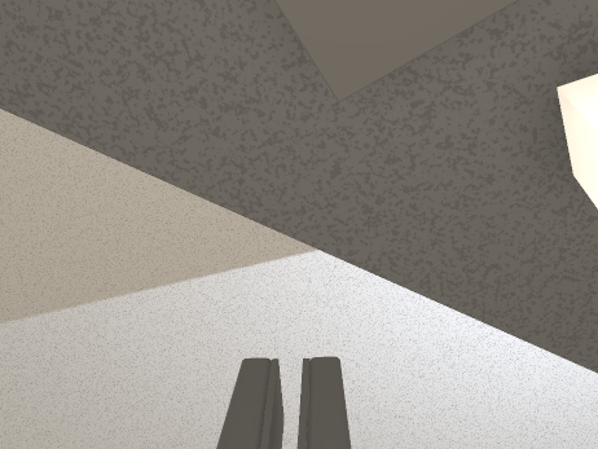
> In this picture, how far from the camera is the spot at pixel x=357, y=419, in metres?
1.524
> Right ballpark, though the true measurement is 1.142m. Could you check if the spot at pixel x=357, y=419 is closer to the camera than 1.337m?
yes
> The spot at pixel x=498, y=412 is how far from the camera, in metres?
1.094
